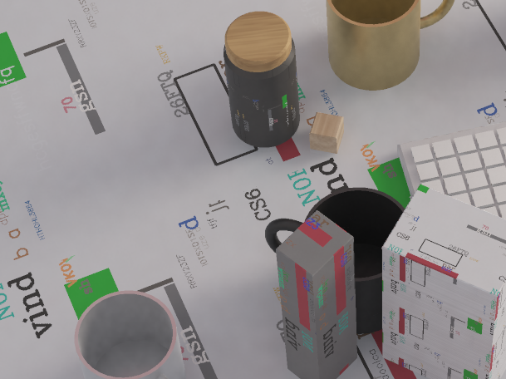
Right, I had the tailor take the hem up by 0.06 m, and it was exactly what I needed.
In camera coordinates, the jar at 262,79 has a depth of 1.56 m.
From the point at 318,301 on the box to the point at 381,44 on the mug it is 0.32 m.
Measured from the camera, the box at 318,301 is 1.4 m away.
